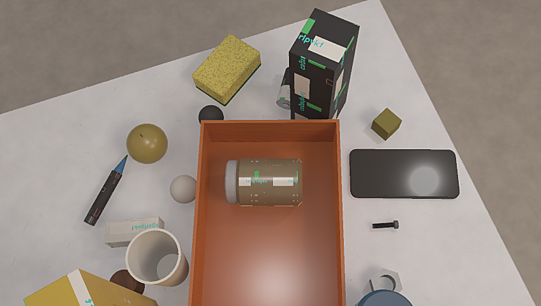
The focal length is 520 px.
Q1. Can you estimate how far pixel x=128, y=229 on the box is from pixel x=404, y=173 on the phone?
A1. Approx. 41.3 centimetres.

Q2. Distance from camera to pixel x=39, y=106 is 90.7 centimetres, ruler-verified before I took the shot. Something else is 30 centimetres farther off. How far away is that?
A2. 120.7 centimetres.

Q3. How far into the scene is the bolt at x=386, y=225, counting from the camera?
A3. Approx. 79.2 centimetres.

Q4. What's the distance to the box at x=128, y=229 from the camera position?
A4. Approx. 78.3 centimetres.

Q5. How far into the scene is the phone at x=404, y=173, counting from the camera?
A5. Approx. 82.1 centimetres.

